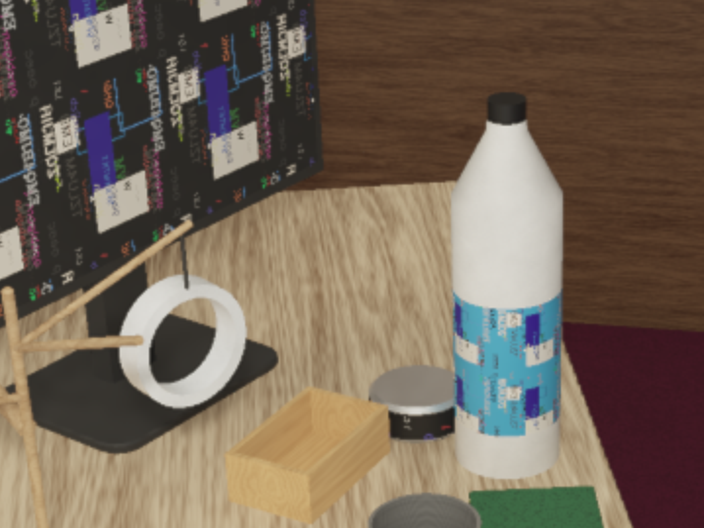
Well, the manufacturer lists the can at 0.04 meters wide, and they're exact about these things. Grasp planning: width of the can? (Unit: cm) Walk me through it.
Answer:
Real size = 4.0 cm (your figure)
There's nothing to calculate: the width is 4.0 cm.
